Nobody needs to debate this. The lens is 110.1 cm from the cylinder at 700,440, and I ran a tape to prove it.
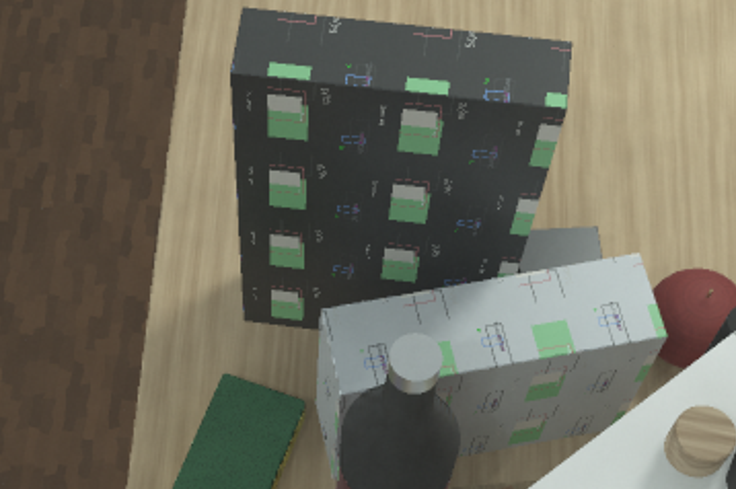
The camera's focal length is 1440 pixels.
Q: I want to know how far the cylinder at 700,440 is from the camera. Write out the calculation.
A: Depth = 110.1 cm (given)
Answer: 110.1 cm
